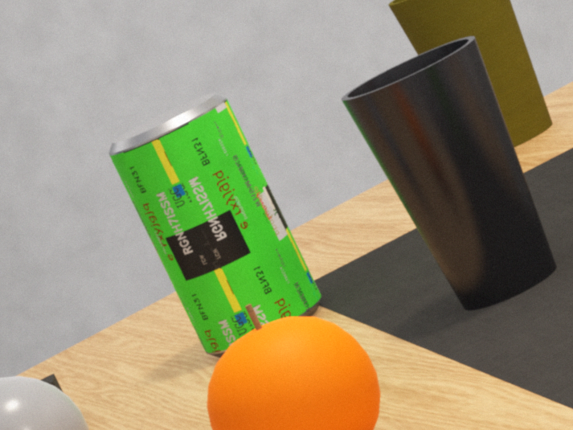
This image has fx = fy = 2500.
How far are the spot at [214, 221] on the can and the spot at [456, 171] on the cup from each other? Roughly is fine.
19 centimeters

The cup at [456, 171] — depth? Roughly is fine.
108 centimeters

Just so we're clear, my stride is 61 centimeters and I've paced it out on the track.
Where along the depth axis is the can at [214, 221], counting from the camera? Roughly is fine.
124 centimeters

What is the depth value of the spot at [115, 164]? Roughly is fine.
126 centimeters

